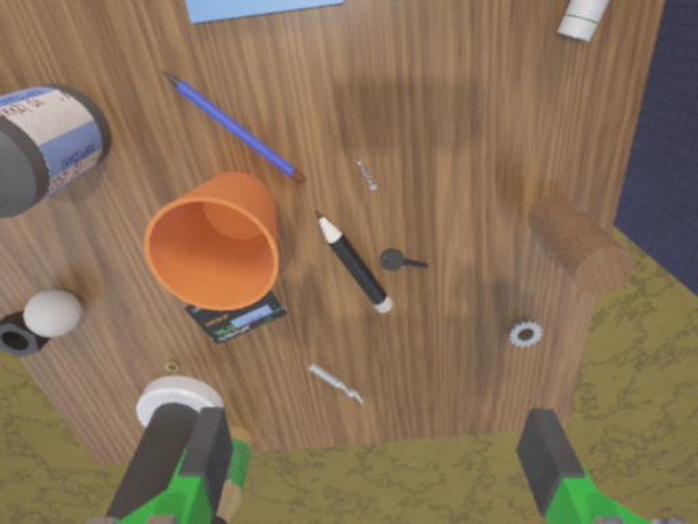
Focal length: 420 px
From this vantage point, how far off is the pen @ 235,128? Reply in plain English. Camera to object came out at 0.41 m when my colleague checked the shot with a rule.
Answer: The distance between the lens and the pen @ 235,128 is 0.41 m.
